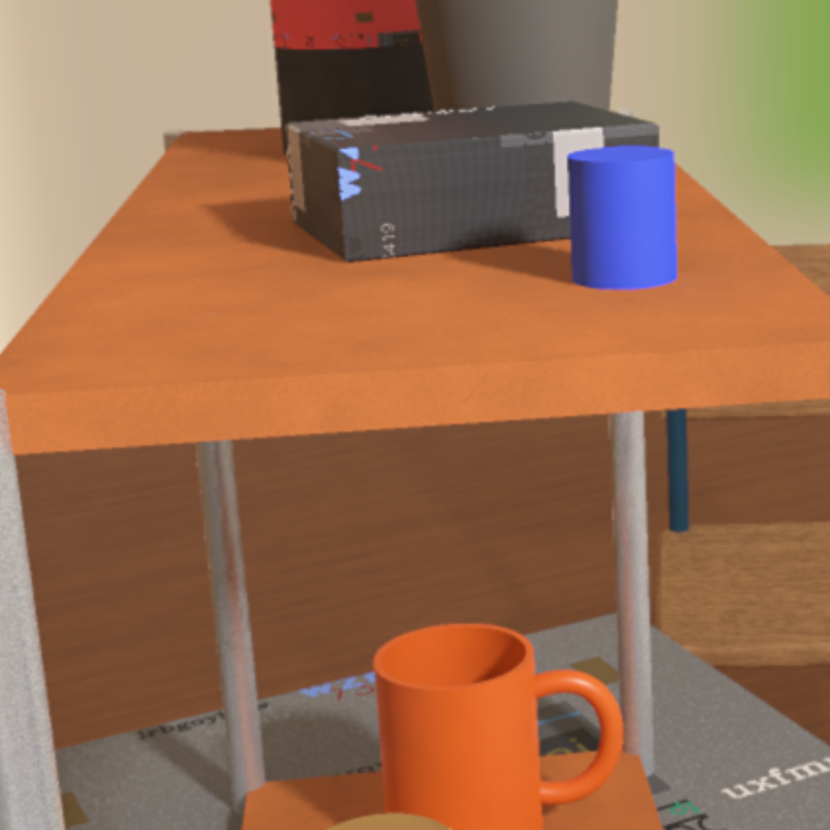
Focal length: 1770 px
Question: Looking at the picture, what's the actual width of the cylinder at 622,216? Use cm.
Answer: 2.5 cm.

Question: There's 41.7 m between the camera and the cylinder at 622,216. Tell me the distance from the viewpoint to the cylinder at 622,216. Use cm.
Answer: That 41.7 m doesn't fit this picture. I'd estimate 41.7 cm.

